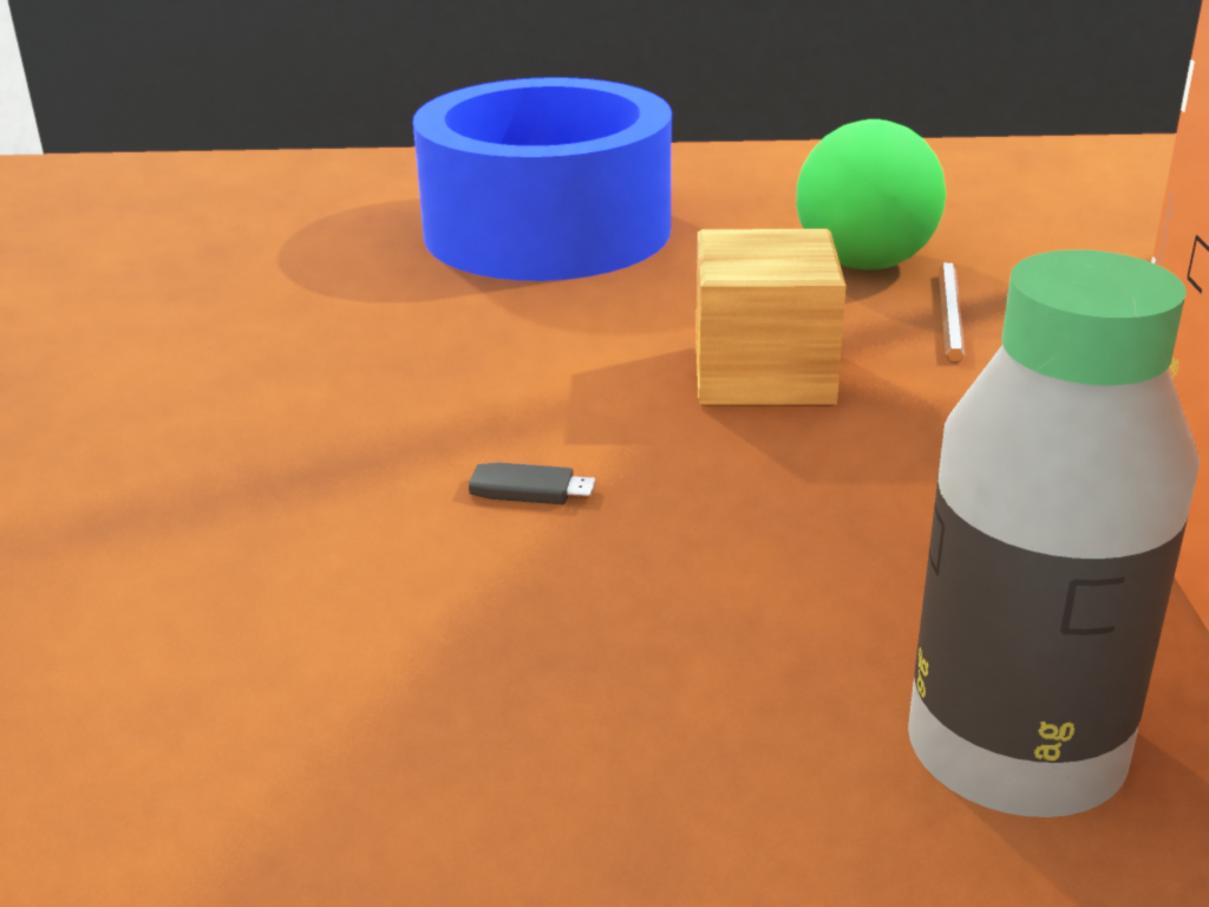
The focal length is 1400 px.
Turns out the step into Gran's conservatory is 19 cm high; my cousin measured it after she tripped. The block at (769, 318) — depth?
Around 42 cm
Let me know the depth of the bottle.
Around 25.2 cm
